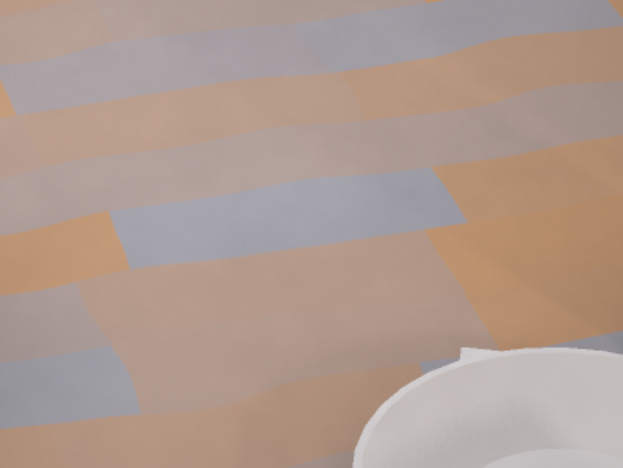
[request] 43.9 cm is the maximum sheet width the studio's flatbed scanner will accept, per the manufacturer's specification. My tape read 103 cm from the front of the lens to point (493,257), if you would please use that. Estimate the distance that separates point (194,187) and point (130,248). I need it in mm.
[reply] About 44 millimeters
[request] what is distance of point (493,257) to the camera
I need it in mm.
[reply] 1030 millimeters
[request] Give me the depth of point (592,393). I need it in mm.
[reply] About 944 millimeters
